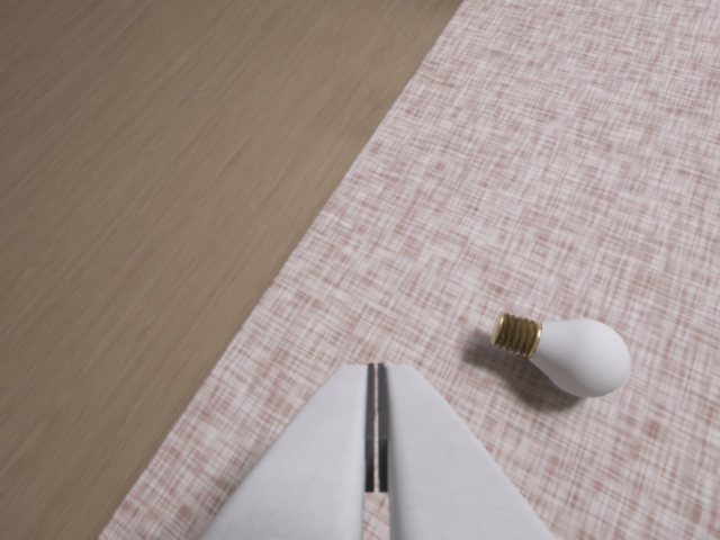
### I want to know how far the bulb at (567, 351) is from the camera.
around 6 inches

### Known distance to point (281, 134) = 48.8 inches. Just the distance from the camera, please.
48.8 inches

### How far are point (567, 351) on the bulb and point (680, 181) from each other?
around 5.2 inches

